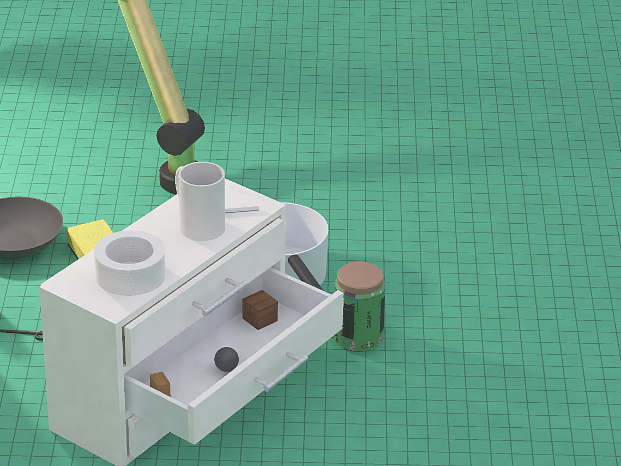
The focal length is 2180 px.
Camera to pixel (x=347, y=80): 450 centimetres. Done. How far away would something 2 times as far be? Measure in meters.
9 m
